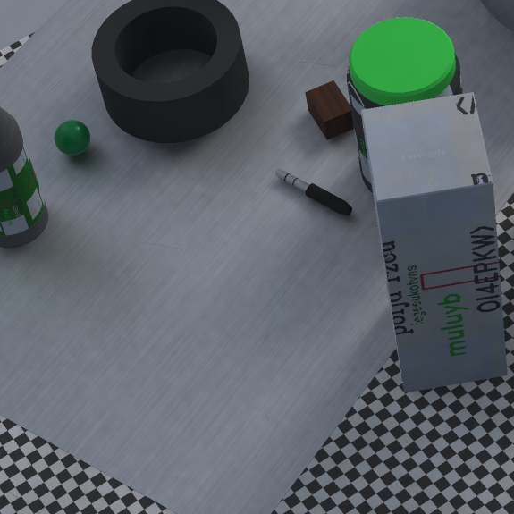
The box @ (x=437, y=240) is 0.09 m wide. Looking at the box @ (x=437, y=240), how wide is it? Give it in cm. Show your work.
Real size: about 9.0 cm, as given
Answer: 9.0 cm
